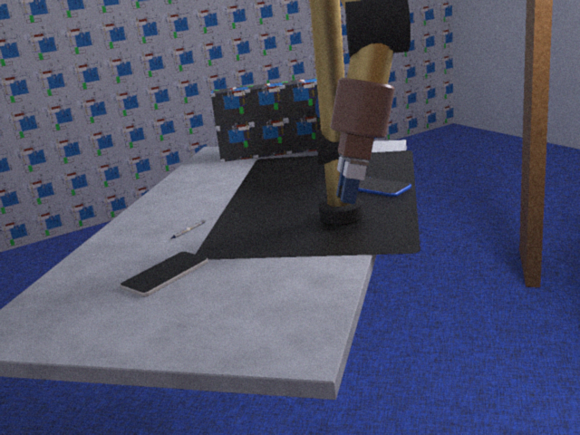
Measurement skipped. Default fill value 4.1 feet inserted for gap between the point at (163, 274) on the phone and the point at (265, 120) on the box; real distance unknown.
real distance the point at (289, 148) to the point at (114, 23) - 8.2 feet
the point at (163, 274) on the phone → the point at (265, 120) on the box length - 2.5 feet
